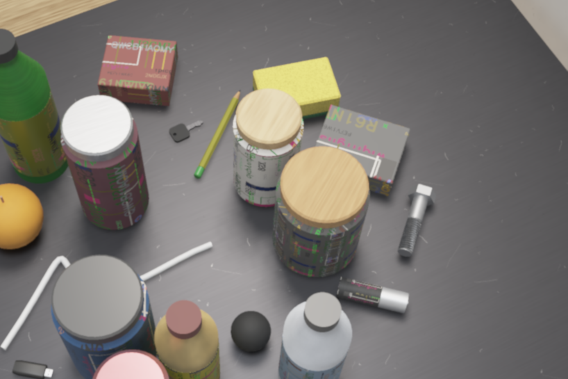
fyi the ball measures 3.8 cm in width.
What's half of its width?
That would be 1.9 cm.

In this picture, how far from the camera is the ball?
85.8 cm.

